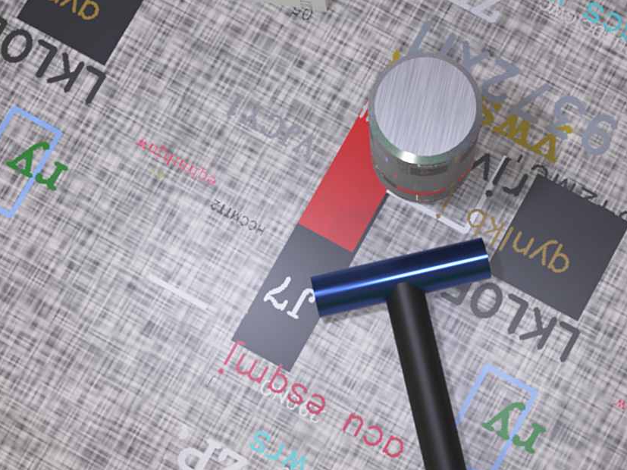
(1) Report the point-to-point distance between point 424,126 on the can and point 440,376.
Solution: 168mm
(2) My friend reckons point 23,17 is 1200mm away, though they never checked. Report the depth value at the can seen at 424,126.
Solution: 948mm
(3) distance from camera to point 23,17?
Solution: 1100mm
